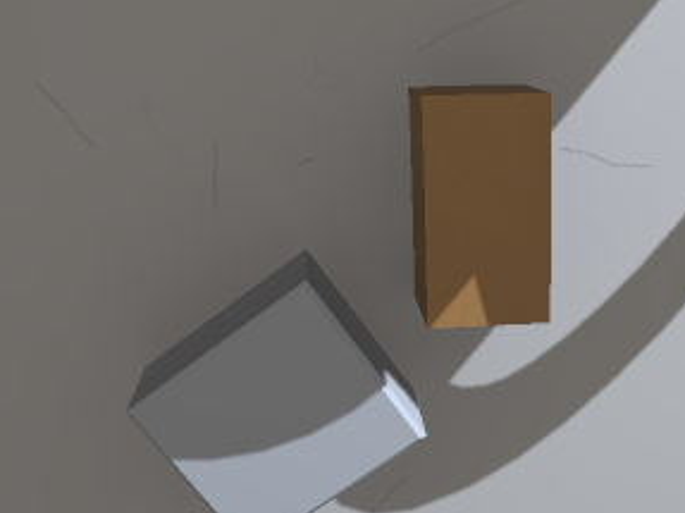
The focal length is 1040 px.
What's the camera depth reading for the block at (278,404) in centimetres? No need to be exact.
~15 cm
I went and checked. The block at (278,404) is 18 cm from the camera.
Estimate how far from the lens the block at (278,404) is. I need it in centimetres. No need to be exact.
18 cm
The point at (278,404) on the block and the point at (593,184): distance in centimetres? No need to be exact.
~8 cm
